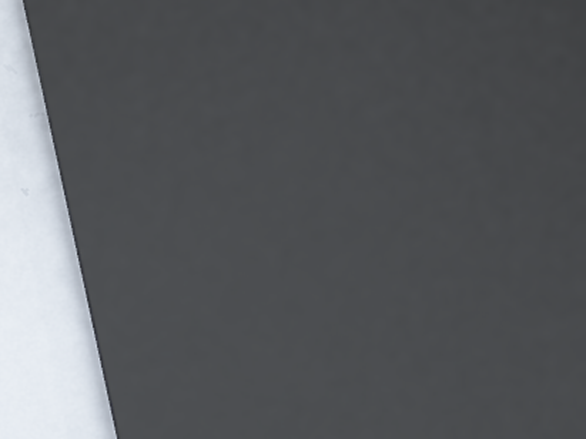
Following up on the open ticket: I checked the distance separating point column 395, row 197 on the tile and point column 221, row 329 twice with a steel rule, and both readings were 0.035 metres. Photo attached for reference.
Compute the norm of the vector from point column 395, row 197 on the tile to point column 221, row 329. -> 0.035 metres
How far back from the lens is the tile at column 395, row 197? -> 0.739 metres
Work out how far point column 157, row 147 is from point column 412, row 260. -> 0.044 metres
